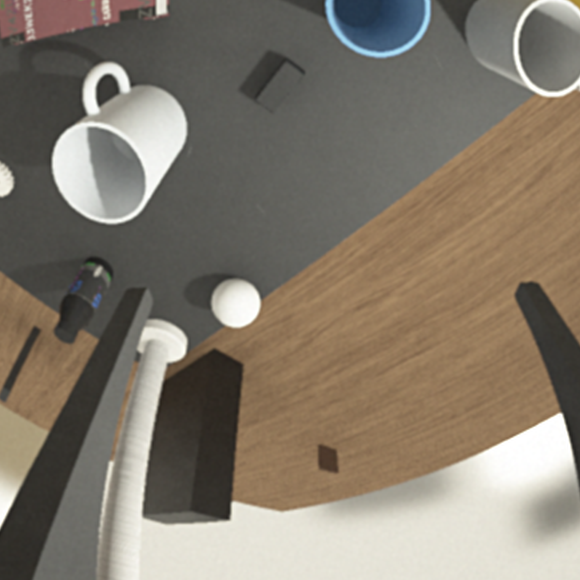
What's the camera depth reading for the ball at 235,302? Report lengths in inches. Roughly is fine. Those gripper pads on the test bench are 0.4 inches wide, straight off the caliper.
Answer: 17 inches.
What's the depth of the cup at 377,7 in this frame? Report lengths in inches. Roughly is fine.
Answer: 10 inches.
